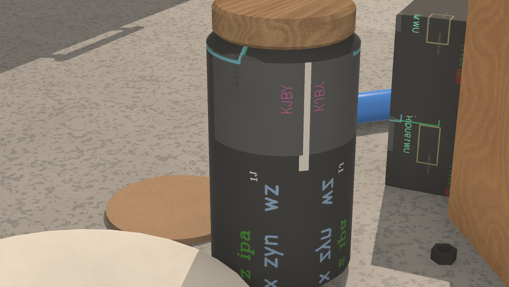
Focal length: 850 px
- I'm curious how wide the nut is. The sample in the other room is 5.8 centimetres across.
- 1.4 centimetres.
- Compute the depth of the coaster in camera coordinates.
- 53.7 centimetres.
